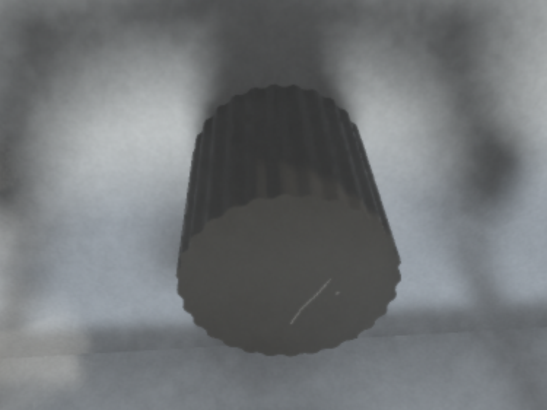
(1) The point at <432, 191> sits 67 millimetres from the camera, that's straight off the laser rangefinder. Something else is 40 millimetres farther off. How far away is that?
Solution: 107 millimetres
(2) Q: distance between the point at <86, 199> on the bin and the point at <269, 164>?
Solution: approximately 29 millimetres
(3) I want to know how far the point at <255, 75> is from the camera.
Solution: approximately 57 millimetres
